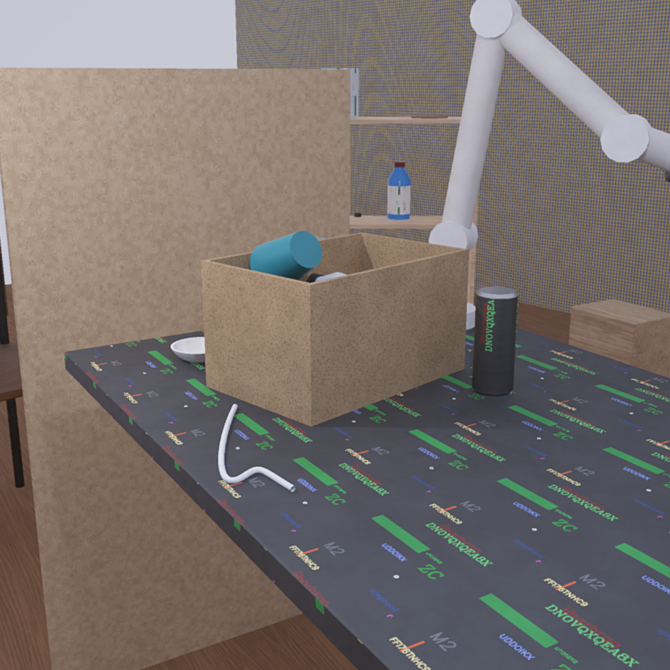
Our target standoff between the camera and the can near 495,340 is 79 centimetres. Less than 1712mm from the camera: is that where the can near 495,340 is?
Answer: Yep
